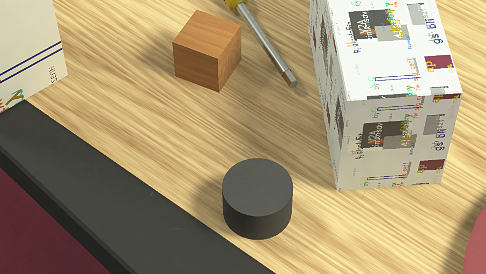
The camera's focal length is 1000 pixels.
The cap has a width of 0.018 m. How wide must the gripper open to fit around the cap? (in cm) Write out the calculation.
Actual size ≈ 1.8 cm (given)
Answer: 1.8 cm
